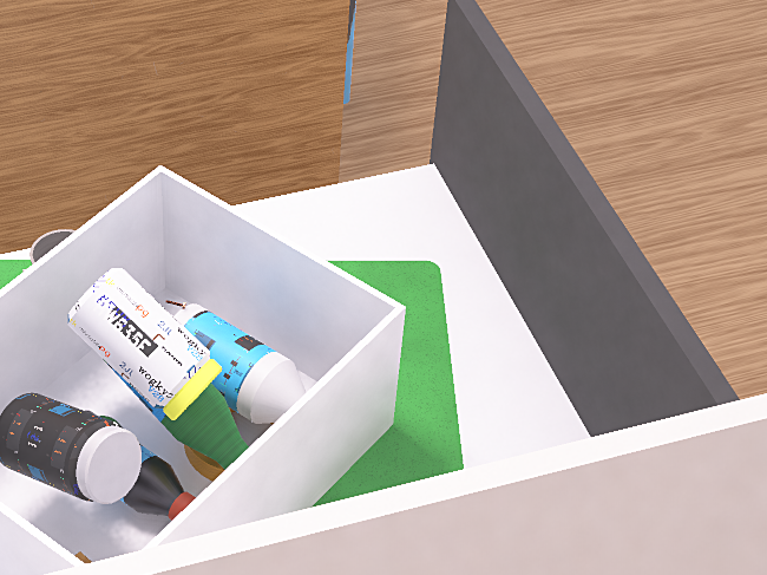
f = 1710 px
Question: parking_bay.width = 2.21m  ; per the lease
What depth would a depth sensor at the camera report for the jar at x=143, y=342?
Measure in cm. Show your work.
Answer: Physical size ~ 6.9 cm
Opposite edges: (117, 370), (170, 314)
Apparent size = sqrt((170 - 117)**2 + (370 - 314)**2) = 77 px
Depth = focal length * physical size / apparent size = 1710 * 6.9 / 77 = 153.2 cm
